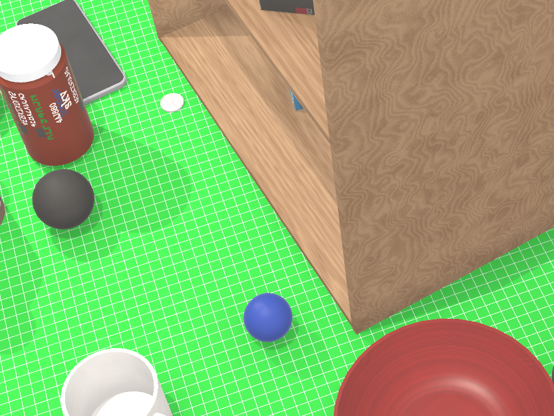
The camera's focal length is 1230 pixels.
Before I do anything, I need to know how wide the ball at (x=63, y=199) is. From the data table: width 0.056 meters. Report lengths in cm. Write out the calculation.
Actual size ≈ 5.6 cm (given)
Answer: 5.6 cm
